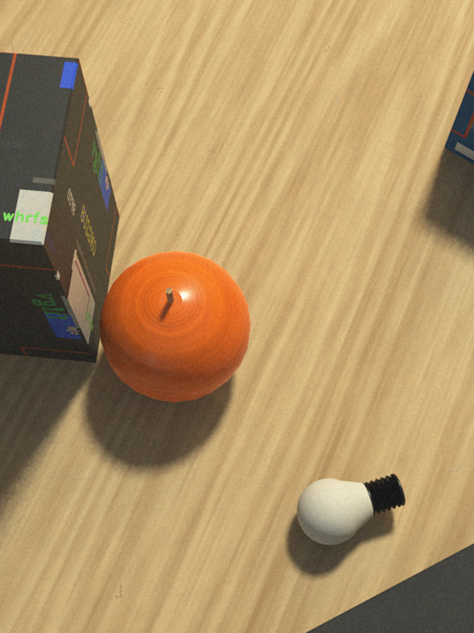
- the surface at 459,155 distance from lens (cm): 45.5
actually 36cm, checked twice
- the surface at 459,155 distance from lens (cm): 36
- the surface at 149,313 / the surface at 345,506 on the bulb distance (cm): 8.5
